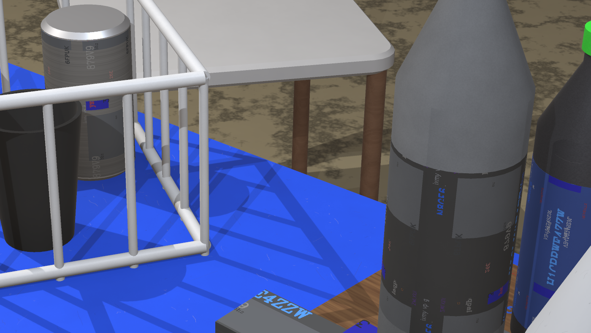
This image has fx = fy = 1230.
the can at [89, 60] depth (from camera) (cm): 89.5
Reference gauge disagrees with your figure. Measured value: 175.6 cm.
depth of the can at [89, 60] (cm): 175.6
